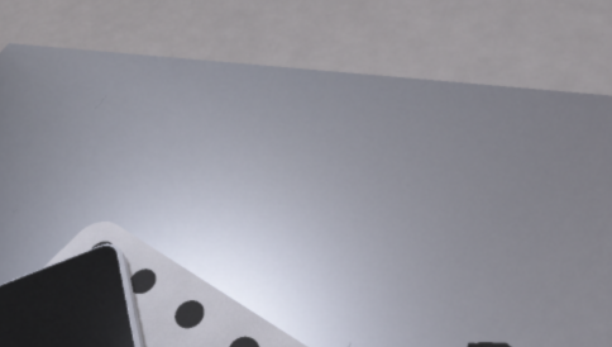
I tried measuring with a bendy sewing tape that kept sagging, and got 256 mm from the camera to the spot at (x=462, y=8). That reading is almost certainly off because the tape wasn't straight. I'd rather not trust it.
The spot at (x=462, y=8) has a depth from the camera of 1707 mm.
